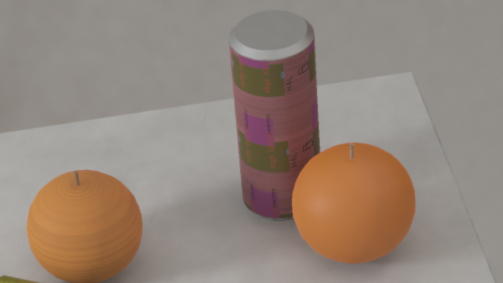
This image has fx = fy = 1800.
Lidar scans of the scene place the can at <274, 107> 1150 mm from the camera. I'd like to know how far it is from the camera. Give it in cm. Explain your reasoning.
Depth = 115.0 cm, as given
There's nothing to calculate: the depth is 115.0 cm.
